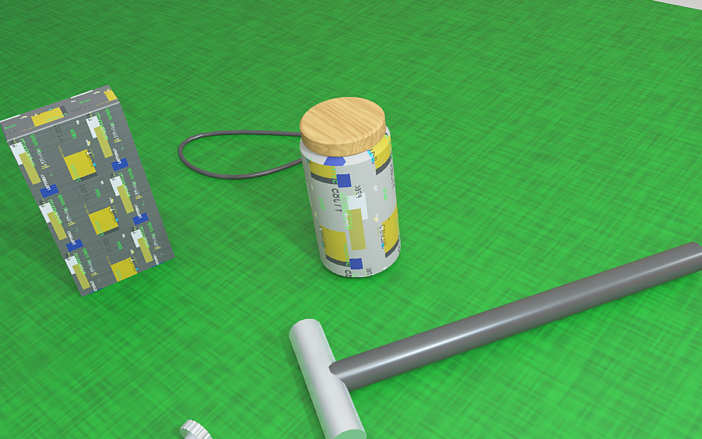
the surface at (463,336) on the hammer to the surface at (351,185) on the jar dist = 144 millimeters.
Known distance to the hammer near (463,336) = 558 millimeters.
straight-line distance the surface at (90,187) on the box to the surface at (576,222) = 426 millimeters.
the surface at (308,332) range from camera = 573 millimeters.
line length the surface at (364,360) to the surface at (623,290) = 213 millimeters.
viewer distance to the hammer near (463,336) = 558 millimeters.
